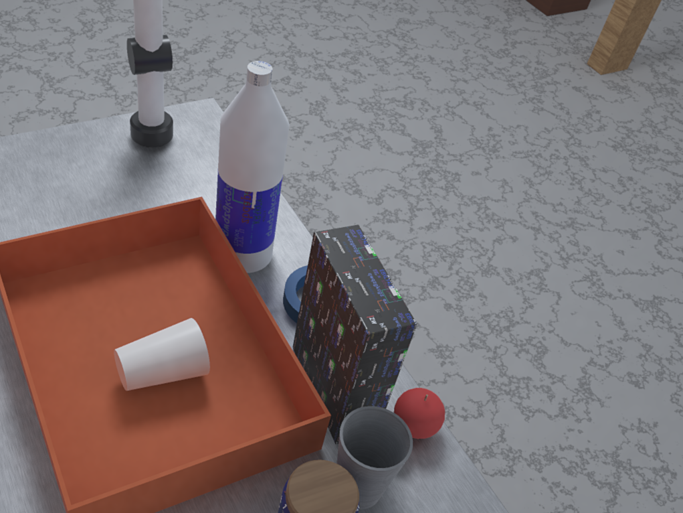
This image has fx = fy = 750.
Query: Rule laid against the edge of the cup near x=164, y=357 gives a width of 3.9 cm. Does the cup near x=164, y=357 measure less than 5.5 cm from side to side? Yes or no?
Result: yes
